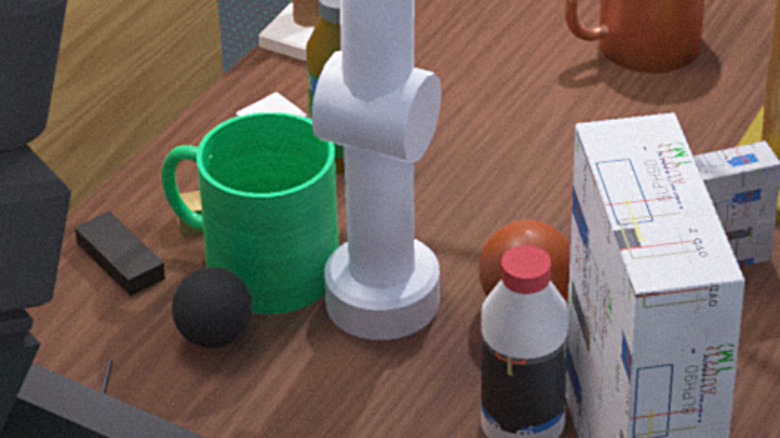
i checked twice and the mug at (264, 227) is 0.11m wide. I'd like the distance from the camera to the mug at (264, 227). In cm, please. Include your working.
True size: about 11.0 cm (your figure)
Endpoints: (205, 245), (335, 177)
Apparent size = sqrt((335 - 205)^2 + (245 - 177)^2) = 147 px
Focal length: about 2160 px
Distance = focal length * true size / apparent size = 2160 * 11.0 / 147 = 161.6 cm
